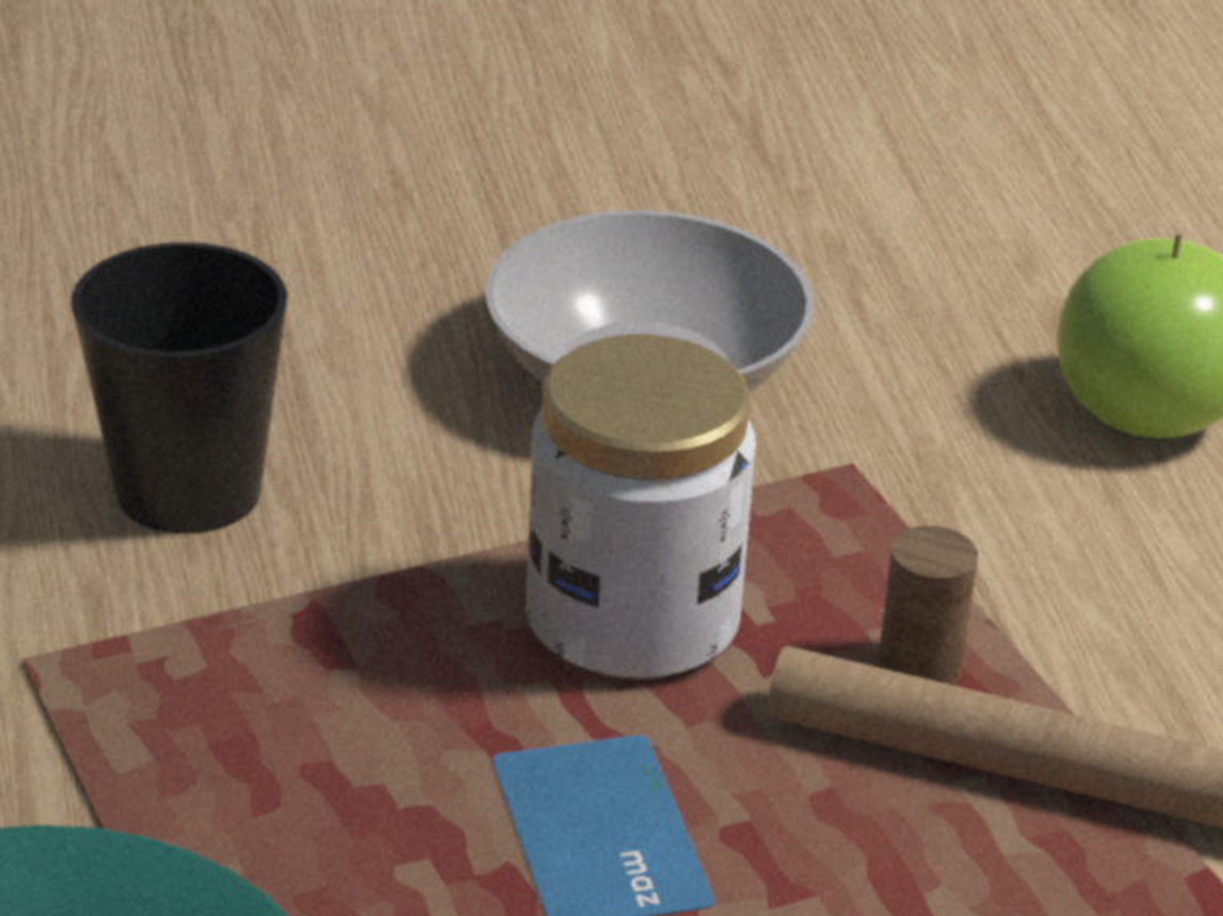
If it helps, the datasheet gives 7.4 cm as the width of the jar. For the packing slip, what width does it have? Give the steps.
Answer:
Real size = 7.4 cm, as given
No estimate is needed, so the answer is 7.4 cm.
